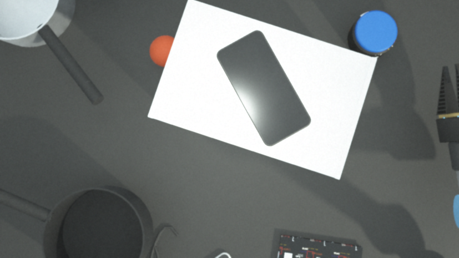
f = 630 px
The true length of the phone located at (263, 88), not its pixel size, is 147mm.
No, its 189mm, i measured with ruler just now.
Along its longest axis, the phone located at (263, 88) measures 189mm.
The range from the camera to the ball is 1414mm.
